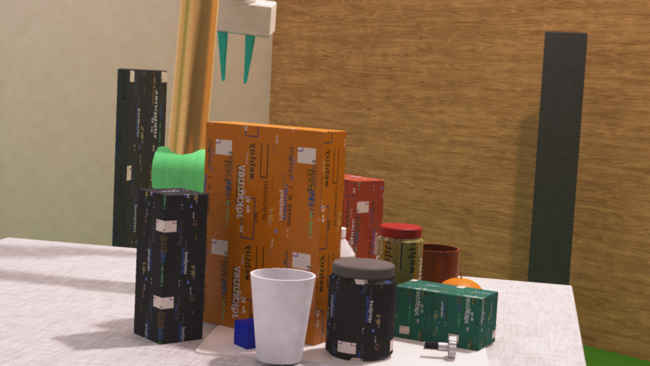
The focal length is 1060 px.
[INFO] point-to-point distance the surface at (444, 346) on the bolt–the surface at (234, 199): 36 centimetres
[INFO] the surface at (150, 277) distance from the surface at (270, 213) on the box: 18 centimetres
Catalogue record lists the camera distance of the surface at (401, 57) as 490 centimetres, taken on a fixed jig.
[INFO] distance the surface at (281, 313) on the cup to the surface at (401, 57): 369 centimetres
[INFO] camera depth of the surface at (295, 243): 143 centimetres
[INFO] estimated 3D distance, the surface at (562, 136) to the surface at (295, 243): 262 centimetres
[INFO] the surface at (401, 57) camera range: 490 centimetres
